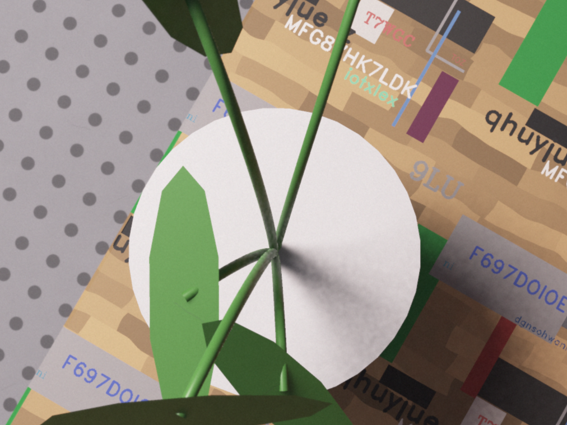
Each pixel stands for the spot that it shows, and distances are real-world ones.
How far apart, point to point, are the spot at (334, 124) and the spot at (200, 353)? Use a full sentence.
The straight-line distance between the spot at (334, 124) and the spot at (200, 353) is 16.9 centimeters.
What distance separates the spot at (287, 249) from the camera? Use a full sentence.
The spot at (287, 249) sits 65.2 centimeters from the camera.
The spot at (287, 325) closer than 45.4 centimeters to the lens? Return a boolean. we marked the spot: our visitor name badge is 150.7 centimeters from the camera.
False.
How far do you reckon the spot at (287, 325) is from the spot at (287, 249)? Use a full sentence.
From the spot at (287, 325) to the spot at (287, 249) it is 3.4 centimeters.
